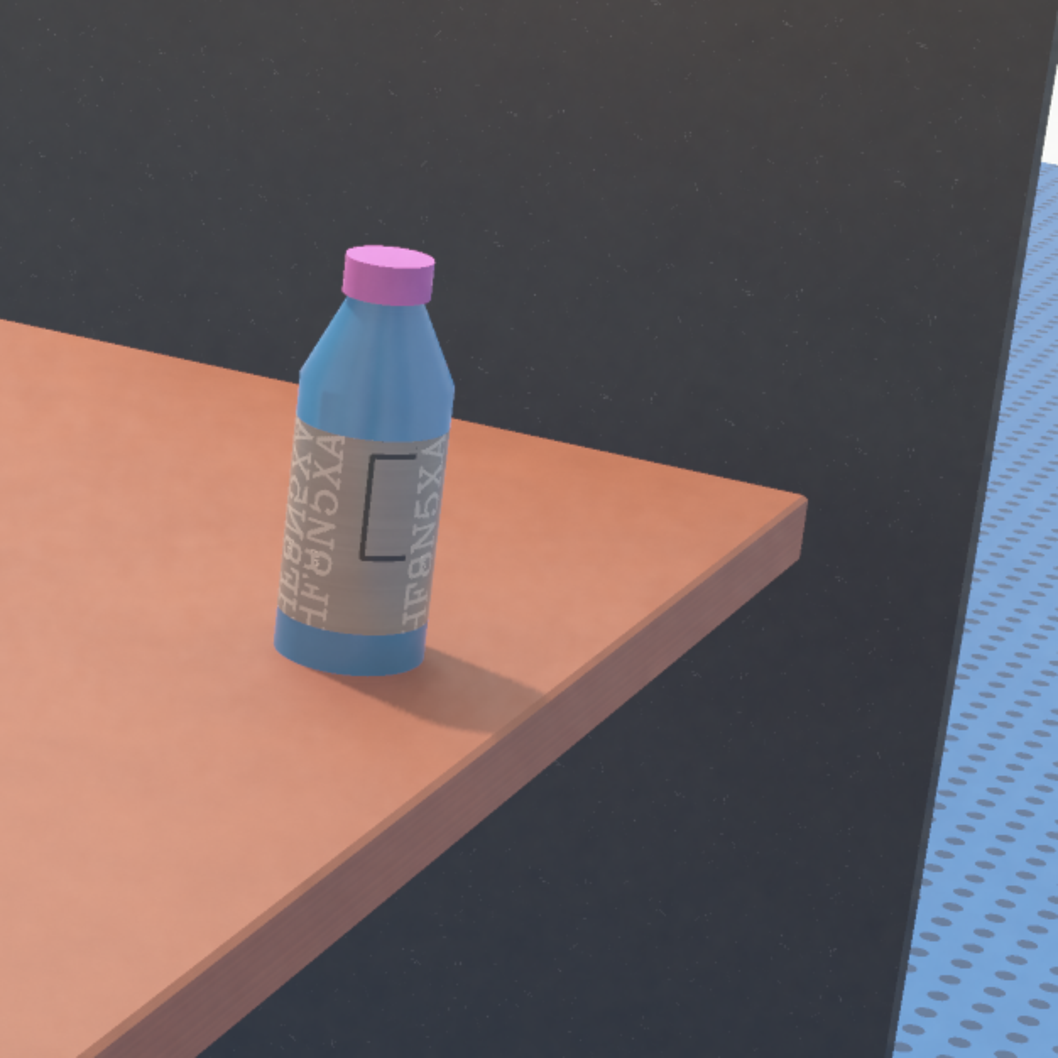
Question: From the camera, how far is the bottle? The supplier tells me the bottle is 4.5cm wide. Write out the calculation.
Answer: True span ≈ 4.5 cm (given)
Edges: (293, 453), (444, 469)
Span in the image = √((444 − 293)² + (469 − 453)²) = 152 px
Focal length ≈ 3360 px
Depth = focal length × true span ÷ span in the image = 3360 × 4.5 ÷ 152 = 99.5 cm
